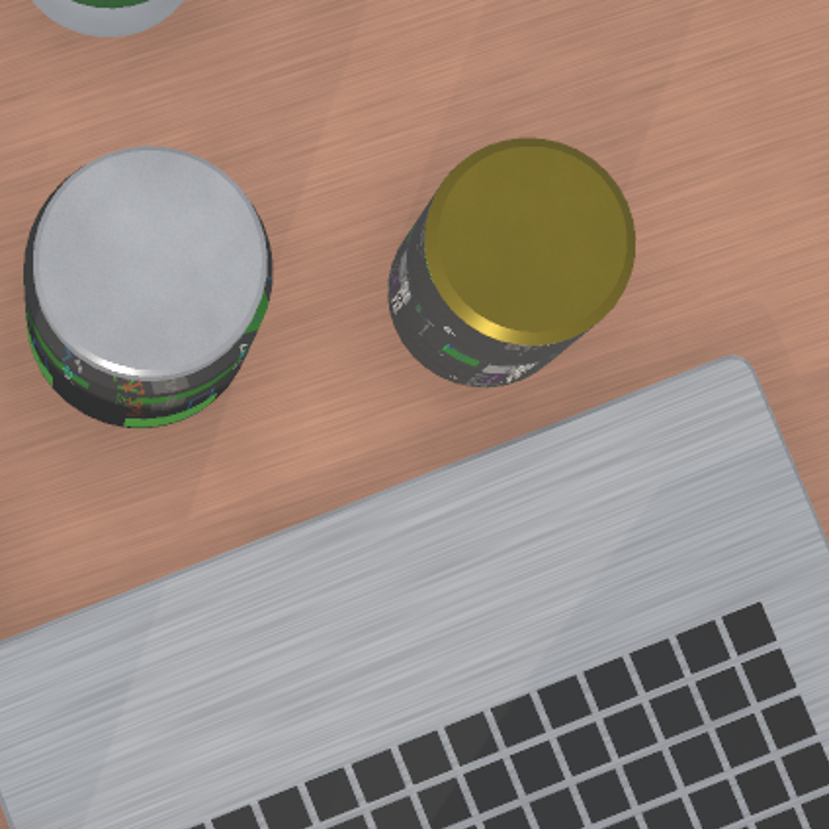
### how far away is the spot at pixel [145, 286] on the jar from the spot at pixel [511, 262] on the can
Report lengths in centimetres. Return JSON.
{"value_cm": 12.8}

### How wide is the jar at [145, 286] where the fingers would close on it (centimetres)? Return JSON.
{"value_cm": 8.7}

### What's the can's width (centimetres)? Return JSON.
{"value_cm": 7.1}

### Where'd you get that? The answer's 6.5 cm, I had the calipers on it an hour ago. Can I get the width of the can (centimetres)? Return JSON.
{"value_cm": 6.5}

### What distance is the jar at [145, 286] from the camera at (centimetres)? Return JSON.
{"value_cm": 82.9}

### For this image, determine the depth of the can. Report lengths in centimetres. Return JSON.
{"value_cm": 83.8}

